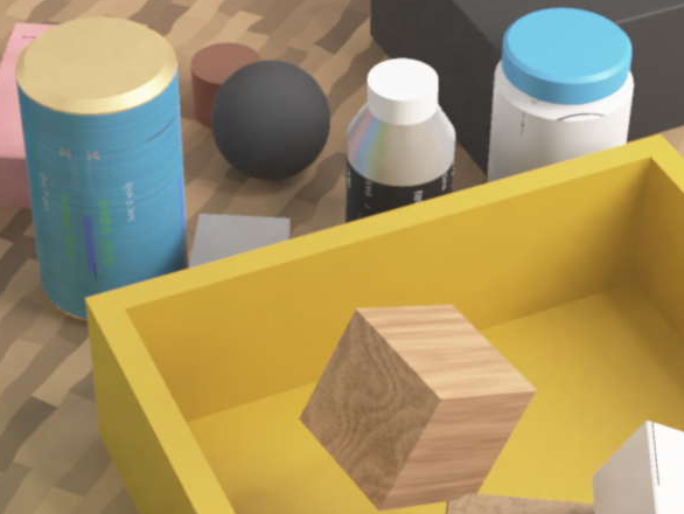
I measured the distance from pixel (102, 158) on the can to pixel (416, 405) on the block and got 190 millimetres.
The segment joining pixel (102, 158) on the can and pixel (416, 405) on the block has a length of 190 millimetres.
